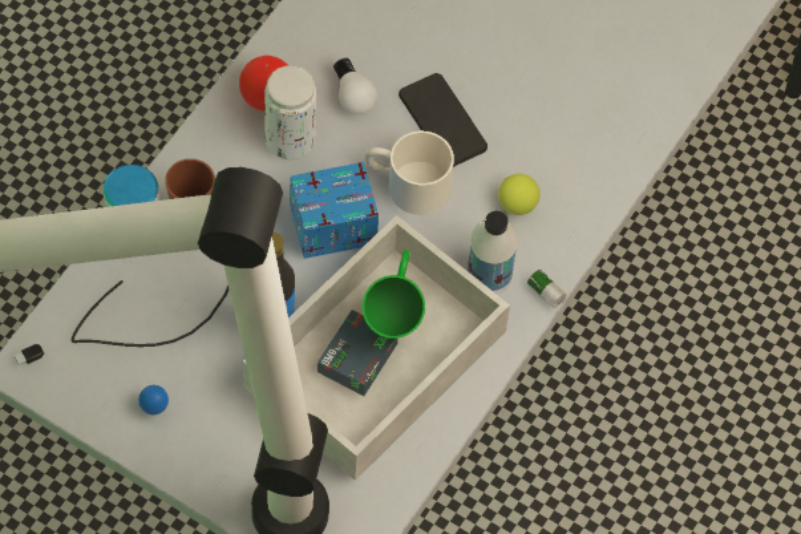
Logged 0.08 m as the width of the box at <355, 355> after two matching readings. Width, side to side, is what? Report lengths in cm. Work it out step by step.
Actual span ≈ 8.0 cm (your figure)
So the width is 8.0 cm.
